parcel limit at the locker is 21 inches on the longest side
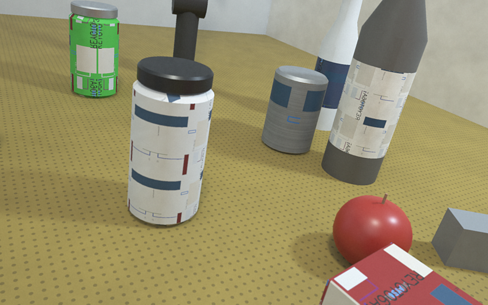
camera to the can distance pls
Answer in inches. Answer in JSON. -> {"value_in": 20.1}
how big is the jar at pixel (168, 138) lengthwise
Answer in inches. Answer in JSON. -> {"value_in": 5.9}
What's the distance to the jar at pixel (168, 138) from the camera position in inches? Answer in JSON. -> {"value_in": 12.3}
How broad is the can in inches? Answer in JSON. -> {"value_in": 2.8}
